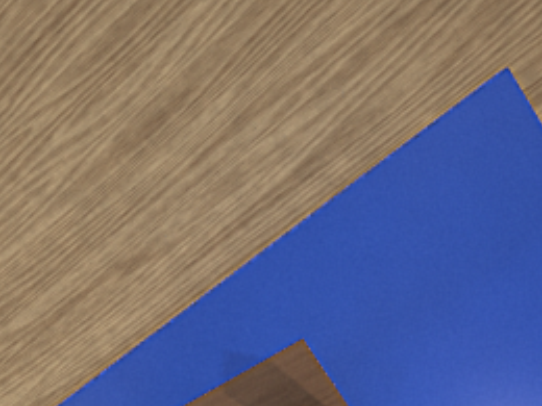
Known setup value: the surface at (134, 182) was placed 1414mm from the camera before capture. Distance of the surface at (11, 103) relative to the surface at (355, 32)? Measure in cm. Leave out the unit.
100
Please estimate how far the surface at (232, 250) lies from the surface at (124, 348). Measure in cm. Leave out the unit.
50.8
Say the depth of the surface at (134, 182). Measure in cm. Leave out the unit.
141.4
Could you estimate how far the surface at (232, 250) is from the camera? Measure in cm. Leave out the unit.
138.9
